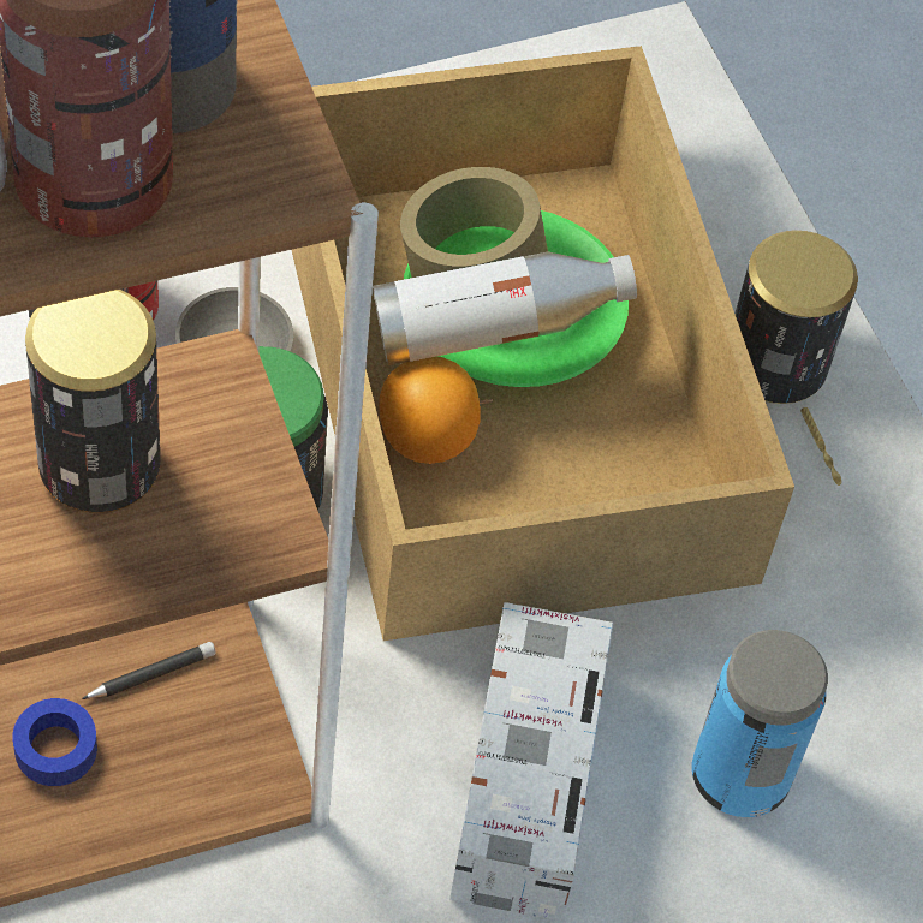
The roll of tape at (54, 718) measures 0.05 meters across.
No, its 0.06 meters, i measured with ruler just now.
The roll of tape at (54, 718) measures 0.06 meters across.
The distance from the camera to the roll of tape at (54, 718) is 1.89 meters.
